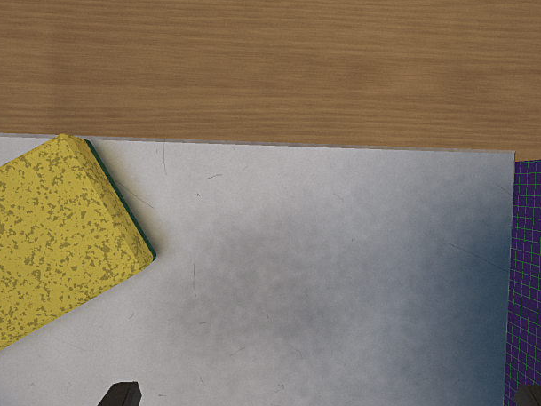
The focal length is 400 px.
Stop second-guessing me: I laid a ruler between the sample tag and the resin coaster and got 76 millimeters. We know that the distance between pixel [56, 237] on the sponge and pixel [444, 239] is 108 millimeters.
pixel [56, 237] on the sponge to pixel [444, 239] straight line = 108 millimeters.
